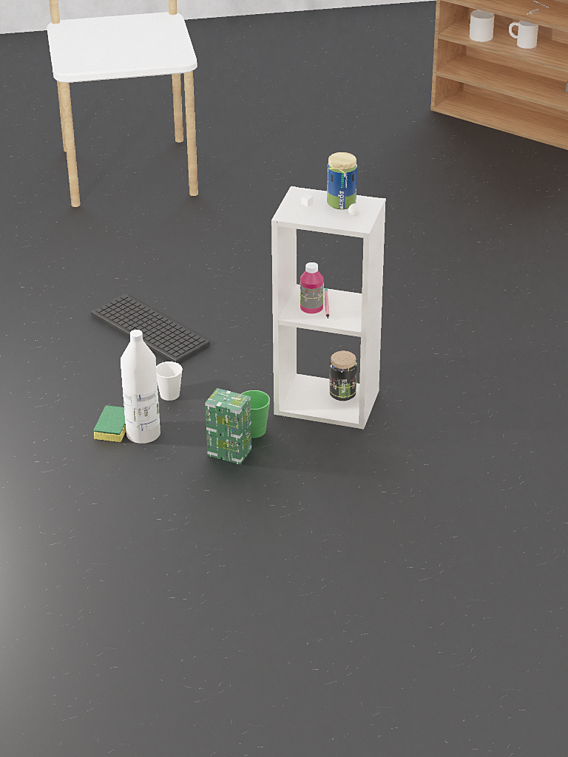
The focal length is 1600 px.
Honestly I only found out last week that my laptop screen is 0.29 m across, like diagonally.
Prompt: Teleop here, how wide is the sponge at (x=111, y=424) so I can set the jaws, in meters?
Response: 0.07 m.

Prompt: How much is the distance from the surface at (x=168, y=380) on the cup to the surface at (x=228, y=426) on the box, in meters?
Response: 0.31 m.

